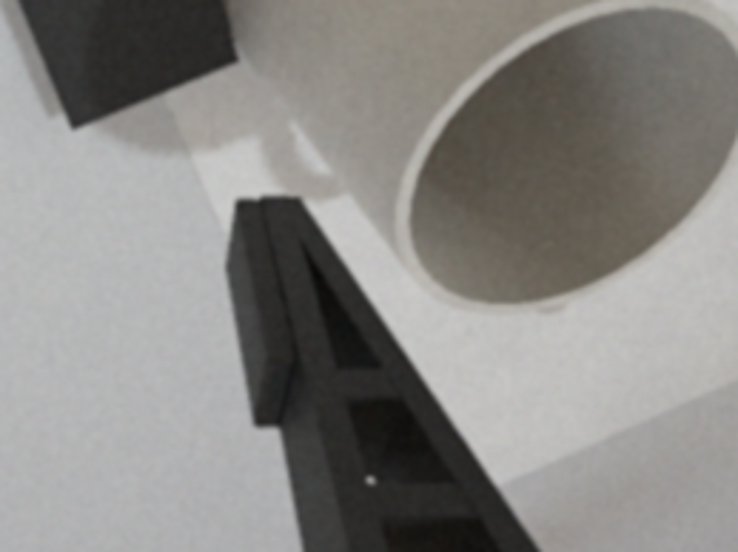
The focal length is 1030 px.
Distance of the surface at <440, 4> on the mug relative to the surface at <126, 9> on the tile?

Approximately 8 cm.

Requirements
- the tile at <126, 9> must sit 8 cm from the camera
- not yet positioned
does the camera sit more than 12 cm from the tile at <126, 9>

yes

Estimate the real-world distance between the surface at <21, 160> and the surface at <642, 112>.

Looks like 16 cm.

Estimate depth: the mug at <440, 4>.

Roughly 22 cm from the viewpoint.

